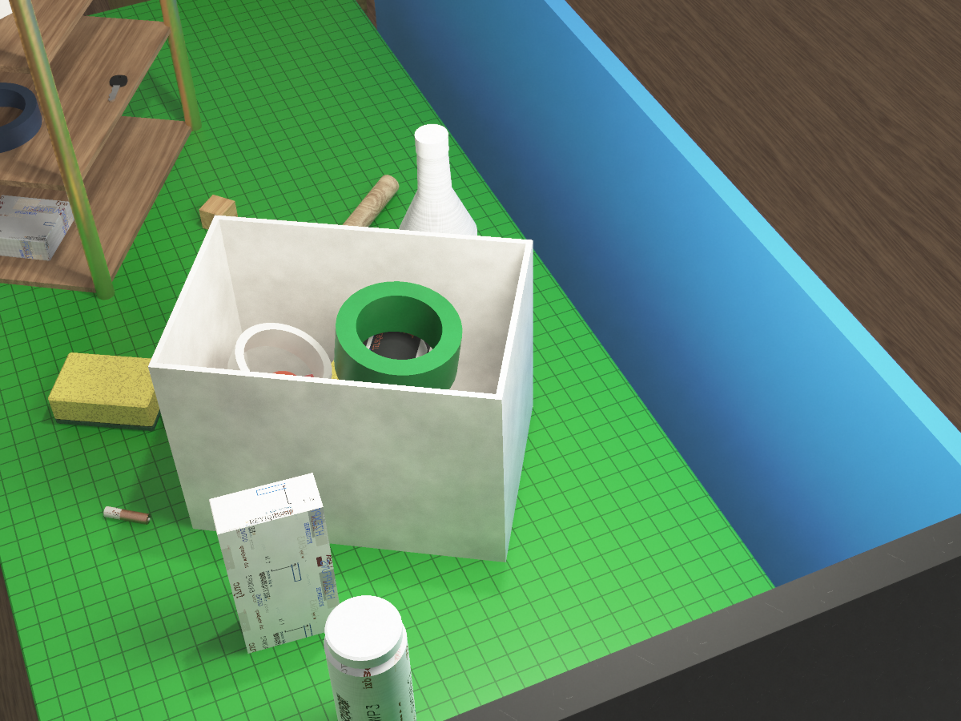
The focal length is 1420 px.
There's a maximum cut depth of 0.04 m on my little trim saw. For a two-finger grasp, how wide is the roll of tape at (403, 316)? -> 0.11 m
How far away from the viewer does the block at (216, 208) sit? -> 1.64 m
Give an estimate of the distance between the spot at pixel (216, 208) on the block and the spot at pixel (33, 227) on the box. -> 0.21 m
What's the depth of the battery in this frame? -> 1.35 m
